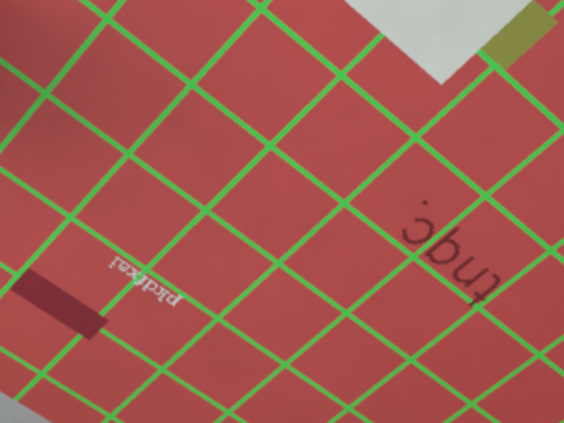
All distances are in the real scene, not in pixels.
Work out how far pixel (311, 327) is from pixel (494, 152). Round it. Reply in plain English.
As the crow flies, pixel (311, 327) to pixel (494, 152) is 10 cm.
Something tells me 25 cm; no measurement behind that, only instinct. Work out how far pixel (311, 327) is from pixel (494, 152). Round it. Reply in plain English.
Pixel (311, 327) and pixel (494, 152) are 10 cm apart.
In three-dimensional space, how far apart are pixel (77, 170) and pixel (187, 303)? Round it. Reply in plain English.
Straight-line distance, pixel (77, 170) to pixel (187, 303): 7 cm.
